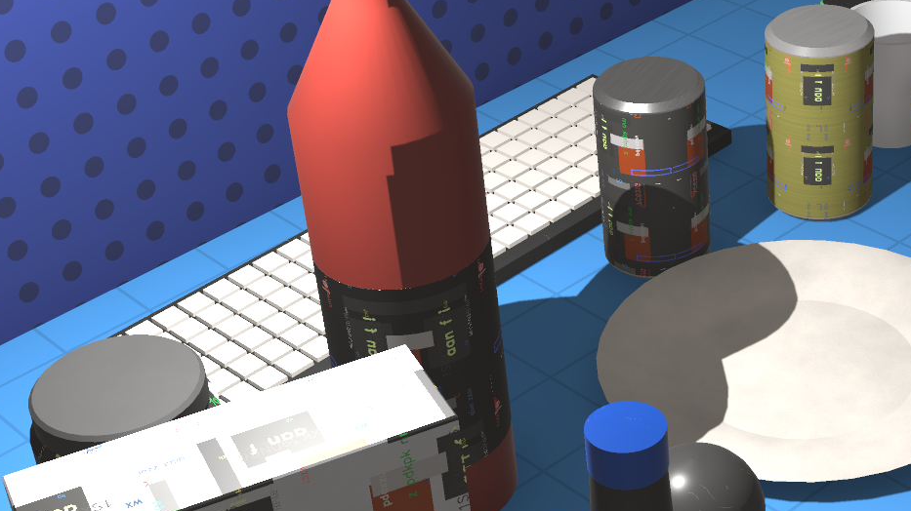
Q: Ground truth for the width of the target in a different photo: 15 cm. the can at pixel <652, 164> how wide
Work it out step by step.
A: Distance ~ 116.2 cm
Edge pixels: (599, 171), (707, 163)
Size in pixels = sqrt((707 - 599)**2 + (171 - 163)**2) = 108 px
Focal length ~ 1960 px
Physical size = distance * size in pixels / focal length = 116.2 * 108 / 1960 = 6.4 cm
